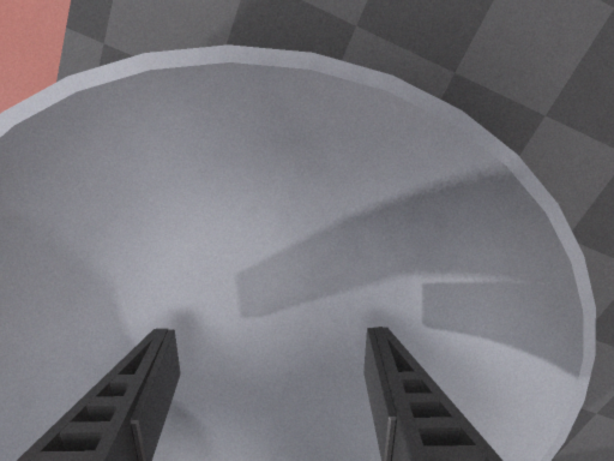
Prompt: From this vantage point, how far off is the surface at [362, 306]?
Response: 145 mm

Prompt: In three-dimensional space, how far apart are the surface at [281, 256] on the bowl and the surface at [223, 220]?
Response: 20 mm

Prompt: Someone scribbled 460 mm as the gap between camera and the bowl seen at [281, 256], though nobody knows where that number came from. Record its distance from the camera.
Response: 136 mm

